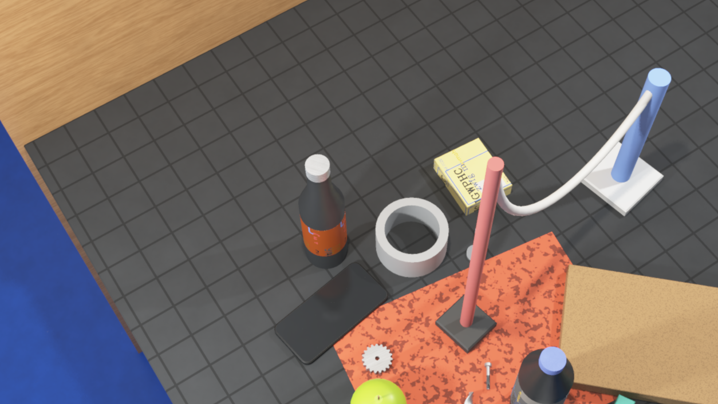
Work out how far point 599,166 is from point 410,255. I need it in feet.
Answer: 1.1 ft
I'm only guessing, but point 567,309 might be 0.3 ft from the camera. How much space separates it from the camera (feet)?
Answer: 4.5 ft
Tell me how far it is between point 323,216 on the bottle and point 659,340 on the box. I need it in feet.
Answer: 1.5 ft
